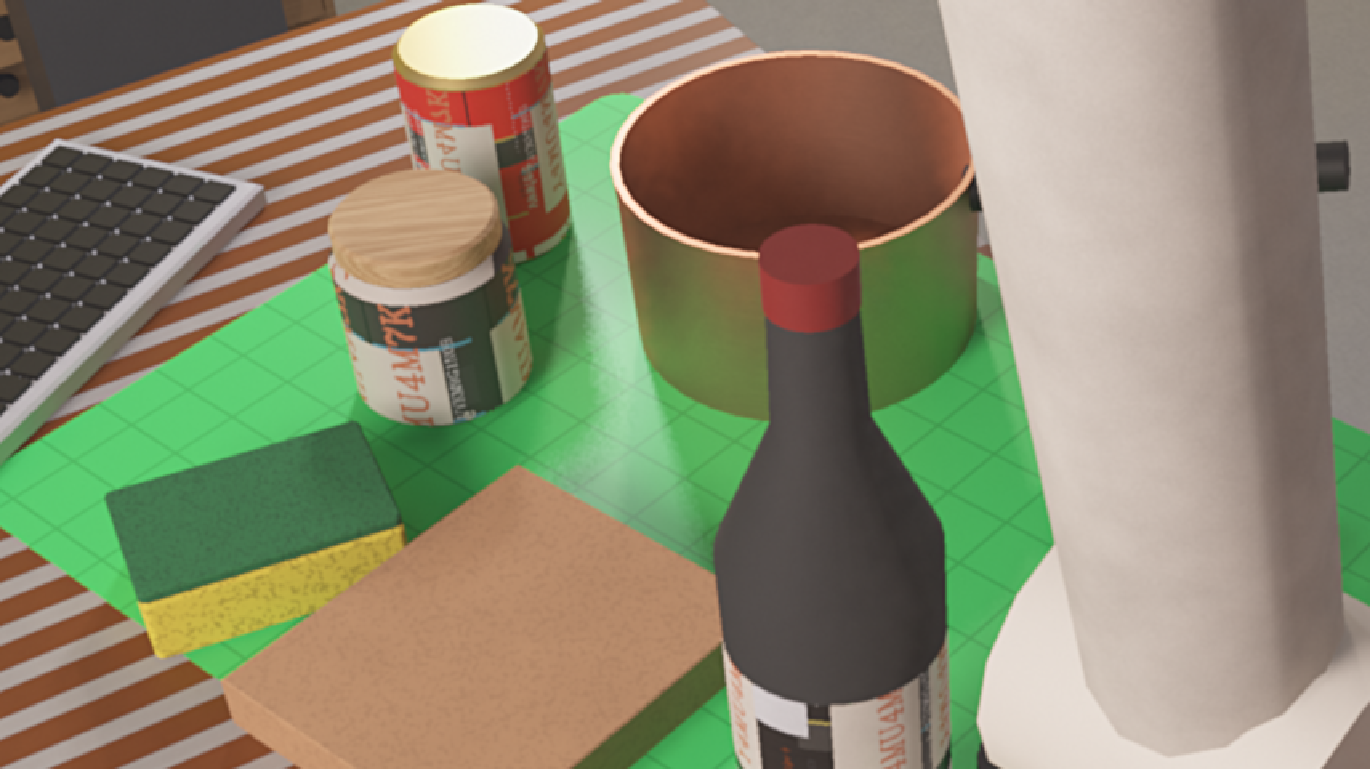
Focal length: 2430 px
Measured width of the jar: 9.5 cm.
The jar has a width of 9.5 cm.
